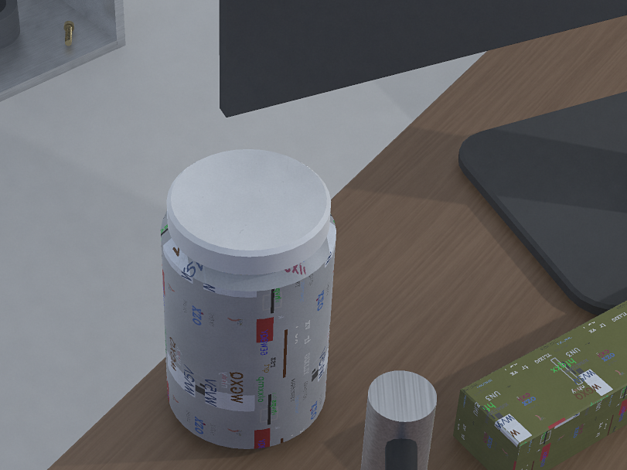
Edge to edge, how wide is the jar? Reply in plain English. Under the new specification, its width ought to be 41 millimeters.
The width of the jar is 79 millimeters.
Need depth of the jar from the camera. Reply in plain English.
The camera sees the jar at a depth of 669 millimeters.
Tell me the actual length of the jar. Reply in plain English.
Along its longest axis, the jar measures 150 millimeters.
